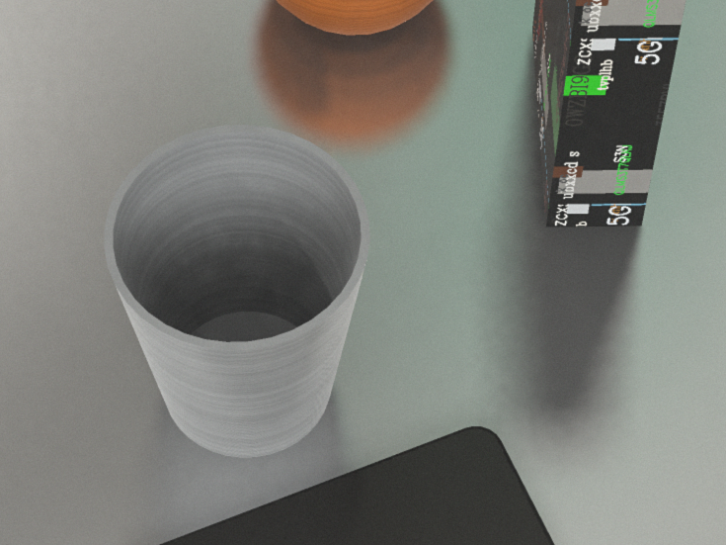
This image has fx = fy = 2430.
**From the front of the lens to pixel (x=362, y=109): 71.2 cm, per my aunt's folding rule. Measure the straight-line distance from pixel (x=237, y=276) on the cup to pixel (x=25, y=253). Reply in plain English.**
It comes to 6.7 cm.

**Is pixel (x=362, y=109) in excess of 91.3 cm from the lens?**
No.

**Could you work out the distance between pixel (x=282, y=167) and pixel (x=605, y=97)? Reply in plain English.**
8.7 cm

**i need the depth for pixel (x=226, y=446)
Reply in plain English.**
64.6 cm.

